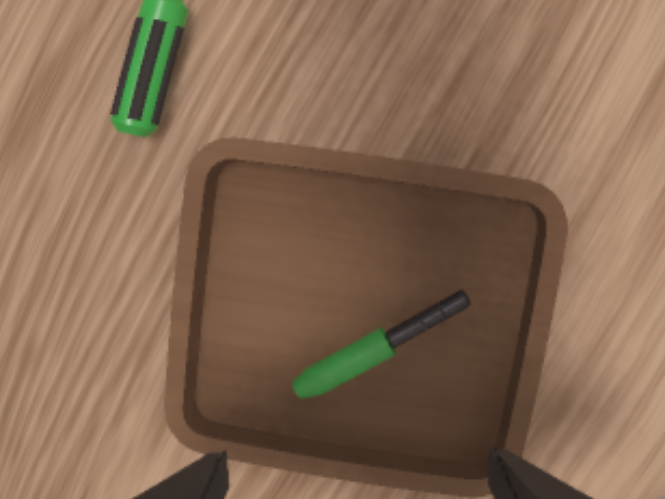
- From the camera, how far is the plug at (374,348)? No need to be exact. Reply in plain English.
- About 21 cm from the camera.
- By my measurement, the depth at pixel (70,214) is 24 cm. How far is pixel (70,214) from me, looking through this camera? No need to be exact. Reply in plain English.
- That's 24 cm.
